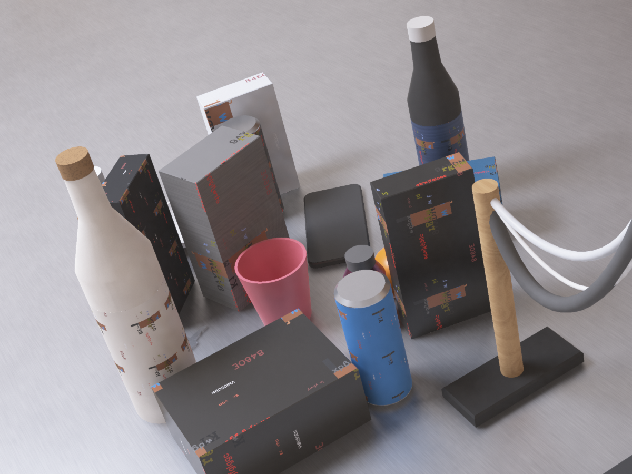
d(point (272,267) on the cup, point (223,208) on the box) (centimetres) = 9
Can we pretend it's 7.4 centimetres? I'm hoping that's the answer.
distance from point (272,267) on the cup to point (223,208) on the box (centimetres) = 9
